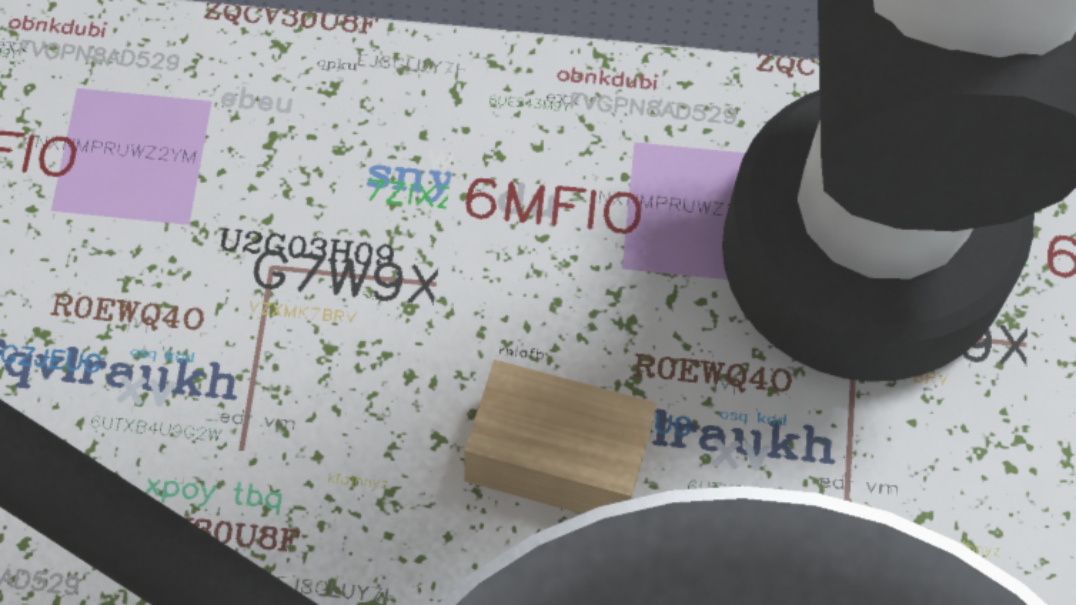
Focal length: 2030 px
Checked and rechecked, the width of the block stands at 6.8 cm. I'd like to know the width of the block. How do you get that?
Physical size ≈ 6.8 cm (from the question)
Answer: 6.8 cm
